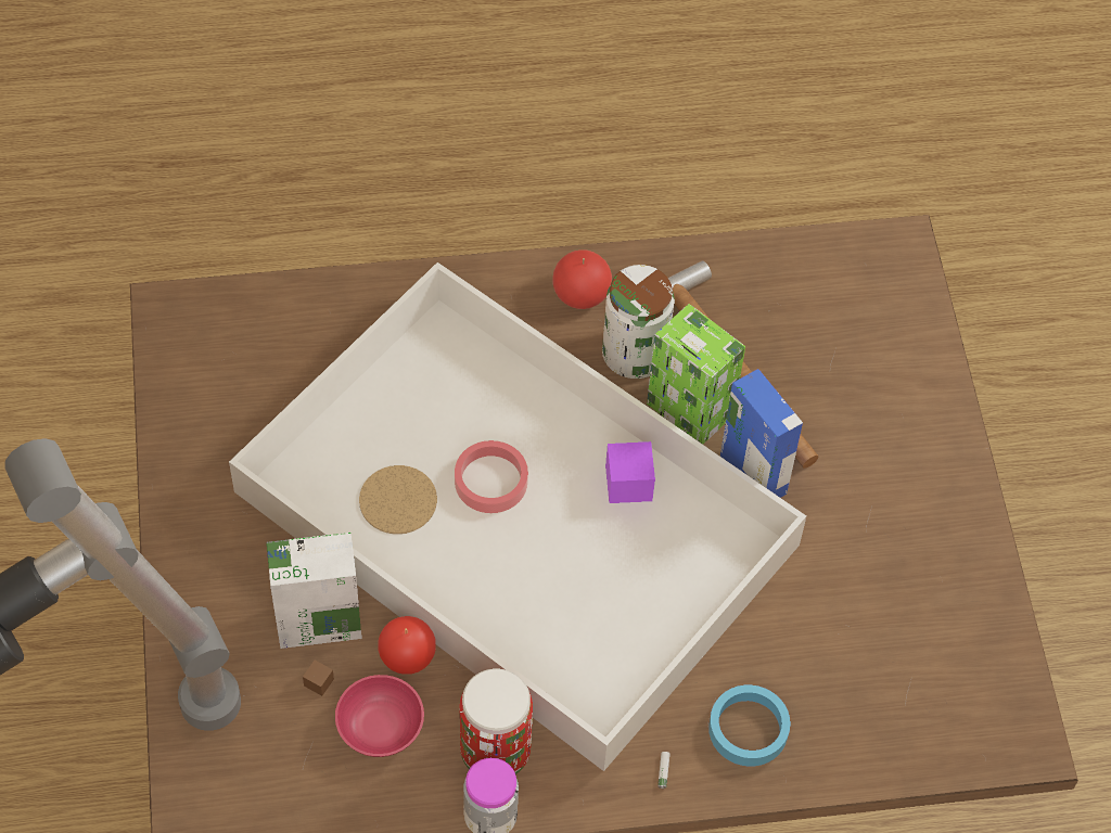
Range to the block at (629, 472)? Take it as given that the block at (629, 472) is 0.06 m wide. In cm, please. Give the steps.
Actual span ~ 6.0 cm (as stated)
Edges: (607, 473), (653, 471)
Span in the image = sqrt((653 - 607)**2 + (473 - 471)**2) = 46 px
Focal length ~ 2330 px
Depth = focal length * actual span / span in the image = 2330 * 6.0 / 46 = 303.9 cm
